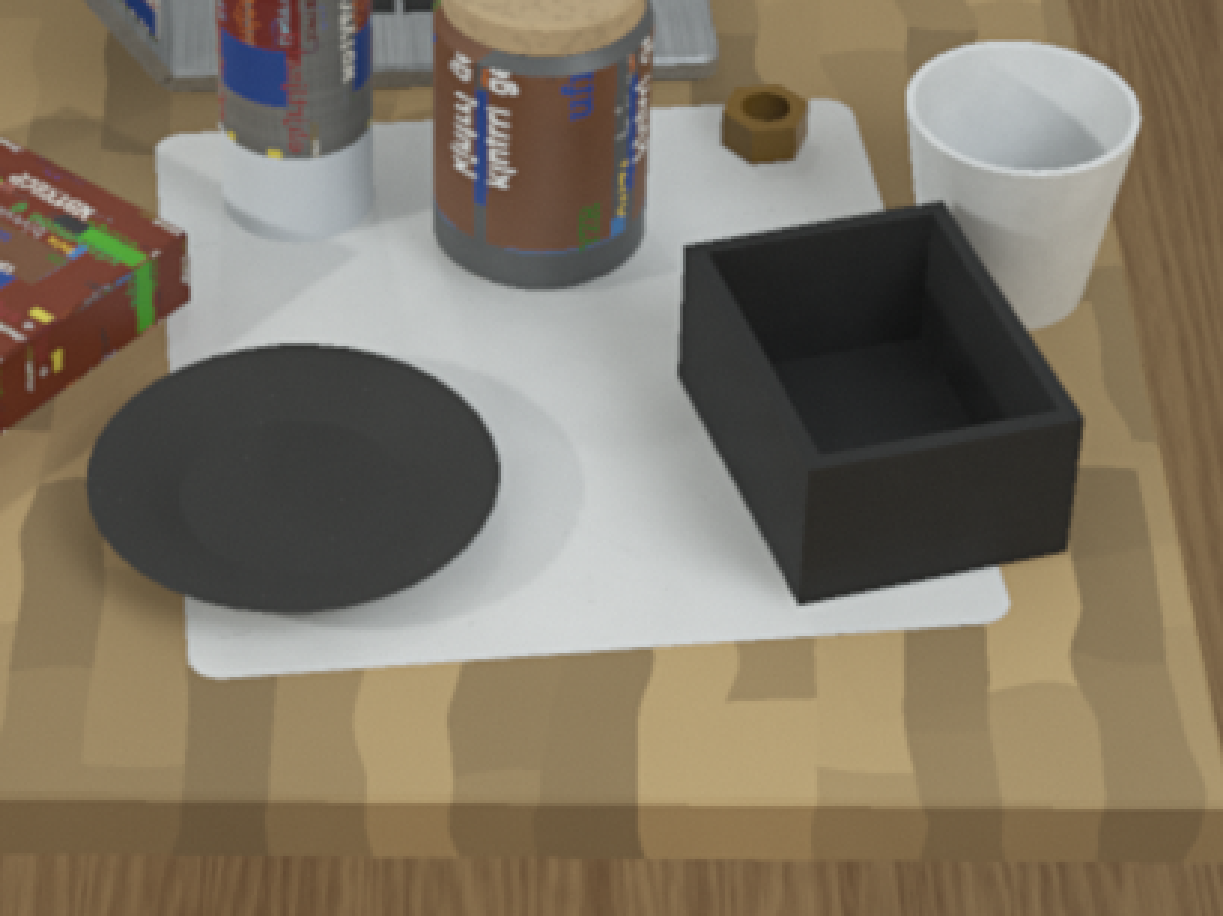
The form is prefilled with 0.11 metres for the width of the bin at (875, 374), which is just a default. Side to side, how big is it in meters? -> 0.13 metres.
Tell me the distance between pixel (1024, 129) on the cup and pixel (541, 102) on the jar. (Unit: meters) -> 0.2 metres.
